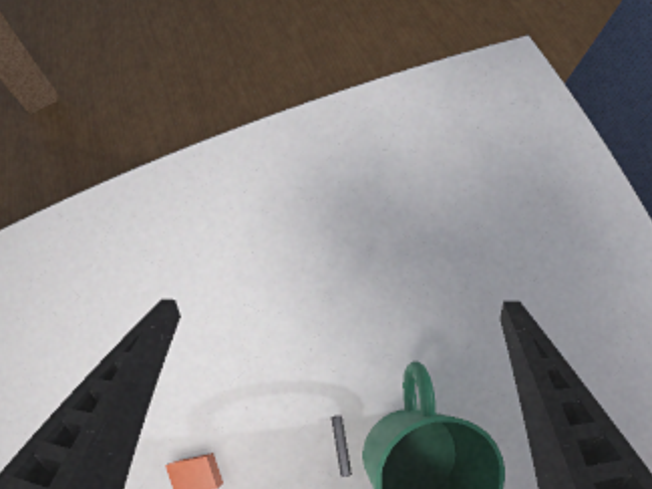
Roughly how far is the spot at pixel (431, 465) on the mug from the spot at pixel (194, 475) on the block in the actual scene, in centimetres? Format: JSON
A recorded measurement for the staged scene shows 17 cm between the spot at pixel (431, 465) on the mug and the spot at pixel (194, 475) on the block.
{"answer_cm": 17}
